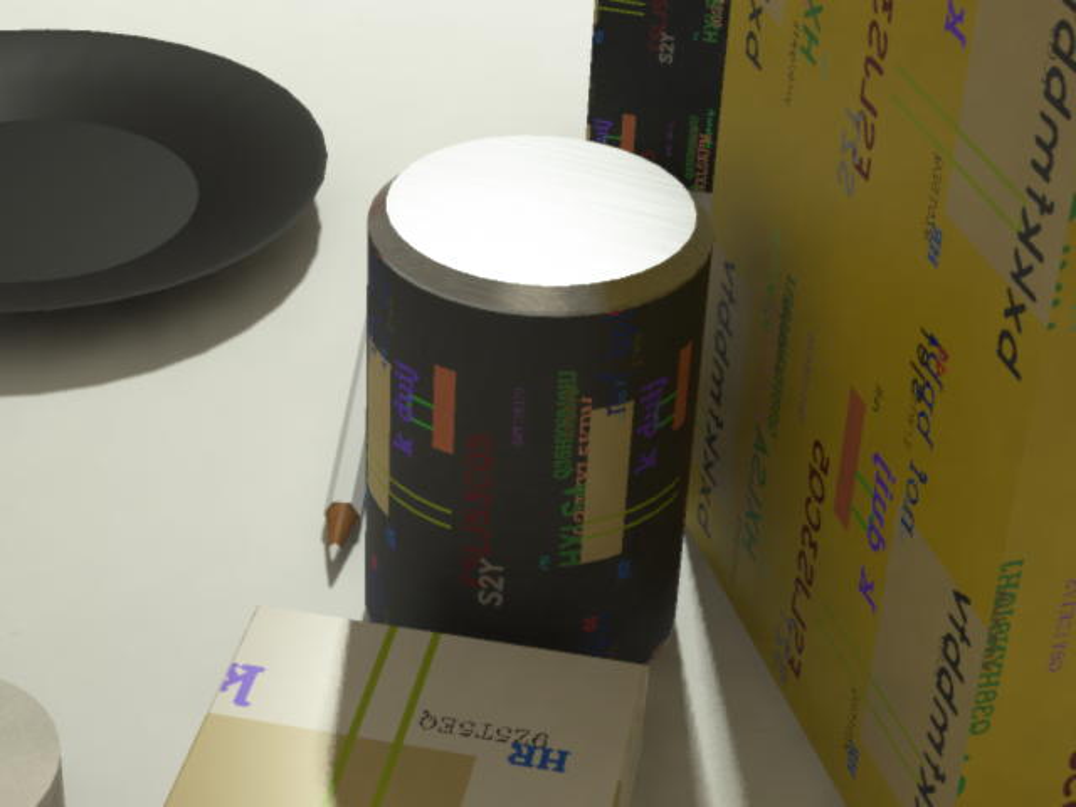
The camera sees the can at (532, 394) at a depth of 47.9 cm.
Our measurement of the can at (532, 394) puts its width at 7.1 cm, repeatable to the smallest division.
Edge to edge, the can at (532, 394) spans 7.1 cm.
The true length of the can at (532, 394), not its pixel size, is 11.2 cm.
